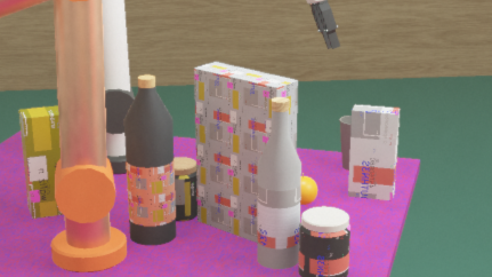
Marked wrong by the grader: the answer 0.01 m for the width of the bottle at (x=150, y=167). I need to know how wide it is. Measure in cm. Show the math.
Depth ≈ 170.2 cm
Opposite edges: (125, 161), (172, 159)
Size in pixels = √((172 - 125)² + (161 - 159)²) = 47 px
Focal length ≈ 930 px
Physical size = depth · size in pixels / focal length = 170.2 · 47 / 930 = 8.6 cm
